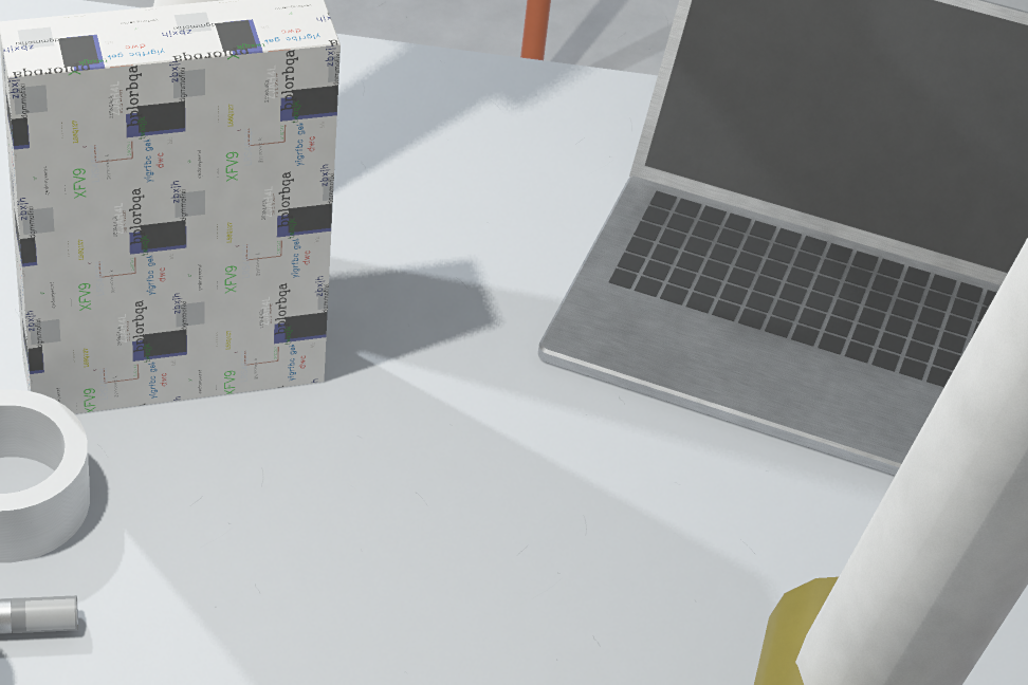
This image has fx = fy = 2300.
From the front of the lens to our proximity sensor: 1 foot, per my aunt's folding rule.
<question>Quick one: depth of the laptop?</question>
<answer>It's roughly 5.5 feet from the lens.</answer>
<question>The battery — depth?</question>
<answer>Somewhere near 4.5 feet.</answer>
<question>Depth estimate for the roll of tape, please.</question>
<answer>Roughly 4.9 feet from the viewpoint.</answer>
